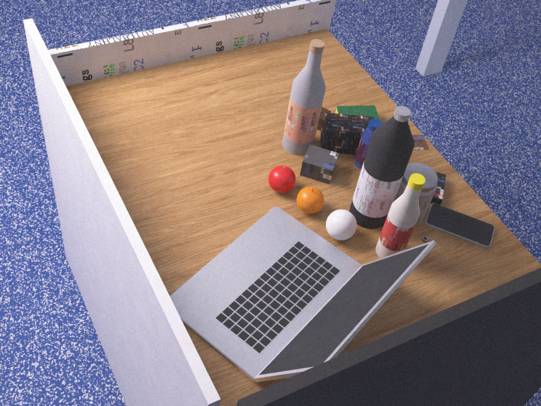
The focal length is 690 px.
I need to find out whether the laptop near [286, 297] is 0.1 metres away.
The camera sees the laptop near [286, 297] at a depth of 1.38 metres.
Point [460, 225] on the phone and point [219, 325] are 0.61 metres apart.
